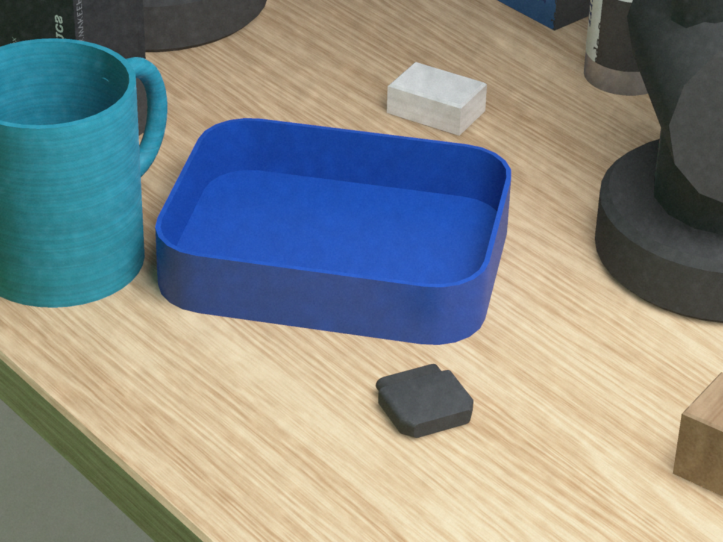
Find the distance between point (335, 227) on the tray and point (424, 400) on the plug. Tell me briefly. Estimated: 5.8 in.
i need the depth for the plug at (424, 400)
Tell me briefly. Approximately 34.1 in.
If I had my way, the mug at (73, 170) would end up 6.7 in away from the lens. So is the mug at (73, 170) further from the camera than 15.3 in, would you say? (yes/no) Yes.
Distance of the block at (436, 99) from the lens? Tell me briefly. About 41.7 in.
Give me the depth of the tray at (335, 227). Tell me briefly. Roughly 38.8 in from the viewpoint.
